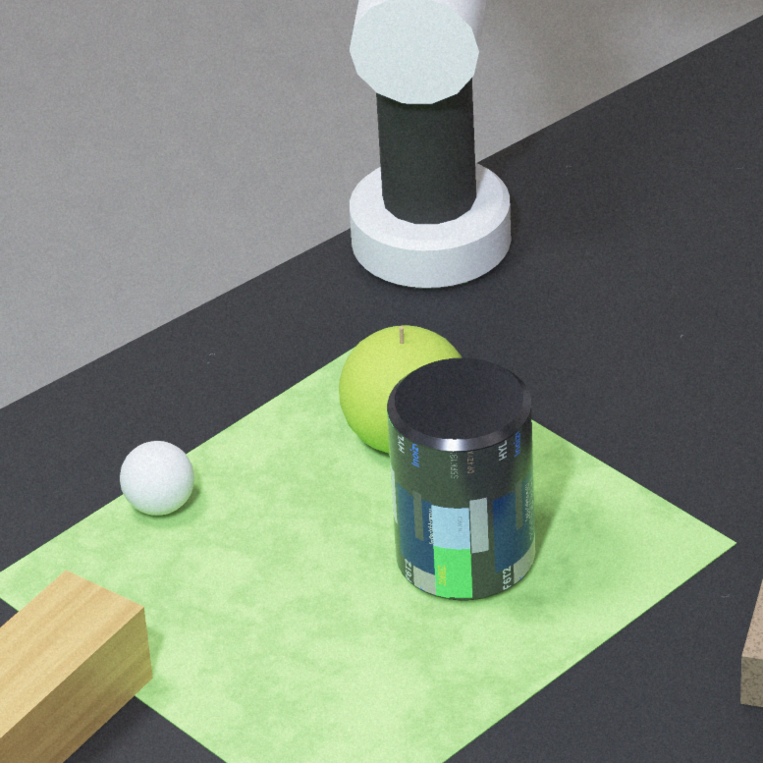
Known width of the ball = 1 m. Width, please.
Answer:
That 1 m doesn't fit this picture. I'd estimate 0.04 m.
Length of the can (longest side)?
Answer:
0.13 m
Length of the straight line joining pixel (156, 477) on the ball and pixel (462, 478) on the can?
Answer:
0.19 m
